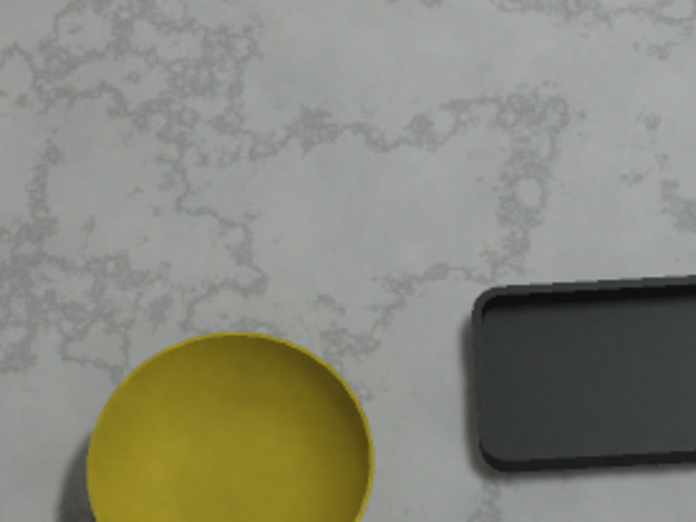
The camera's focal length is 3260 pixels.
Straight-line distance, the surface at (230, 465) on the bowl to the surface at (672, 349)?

About 0.3 m, straight-line.

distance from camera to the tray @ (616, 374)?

2.14 m or so.

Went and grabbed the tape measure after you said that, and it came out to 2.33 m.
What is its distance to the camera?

It's 2.33 m away.

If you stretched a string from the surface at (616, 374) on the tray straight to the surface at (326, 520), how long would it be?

0.23 m

